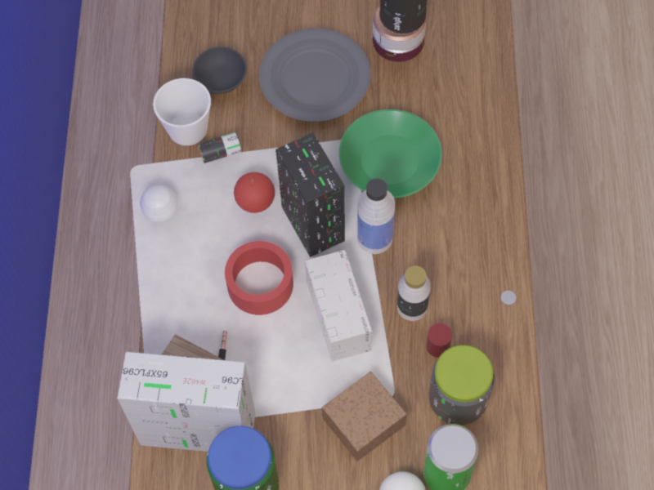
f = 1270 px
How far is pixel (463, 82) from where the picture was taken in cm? about 205 cm
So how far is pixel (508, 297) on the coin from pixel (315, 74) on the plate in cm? about 49 cm
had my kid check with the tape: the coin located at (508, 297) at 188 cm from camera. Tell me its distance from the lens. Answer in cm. 188 cm
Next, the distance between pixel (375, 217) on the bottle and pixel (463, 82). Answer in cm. about 36 cm
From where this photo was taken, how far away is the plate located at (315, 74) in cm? about 206 cm
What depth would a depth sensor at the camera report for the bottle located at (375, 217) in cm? about 182 cm
